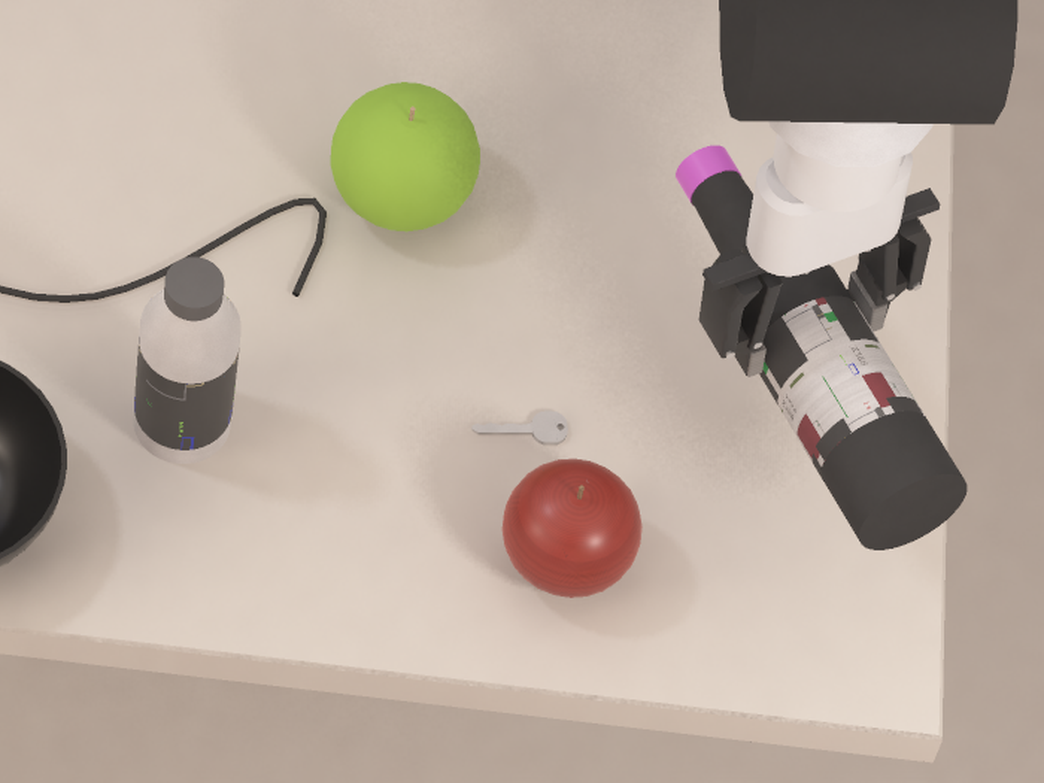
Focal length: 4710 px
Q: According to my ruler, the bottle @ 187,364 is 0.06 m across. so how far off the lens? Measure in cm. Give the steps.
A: Real size ≈ 6.0 cm, as given
Endpoints: (137, 355), (236, 365)
Size in pixels = √((236 − 137)² + (365 − 355)²) = 100 px
Depth = focal length × real size / size in pixels = 4710 × 6.0 / 100 = 282.6 cm
